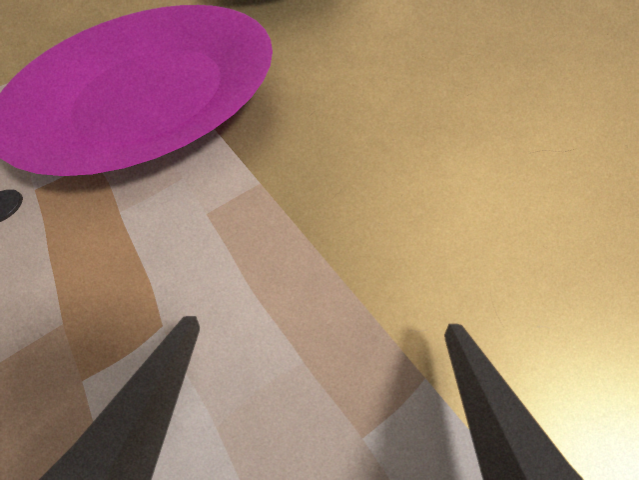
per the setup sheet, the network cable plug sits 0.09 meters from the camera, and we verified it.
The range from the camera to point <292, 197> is 0.156 meters.
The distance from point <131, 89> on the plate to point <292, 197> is 0.152 meters.
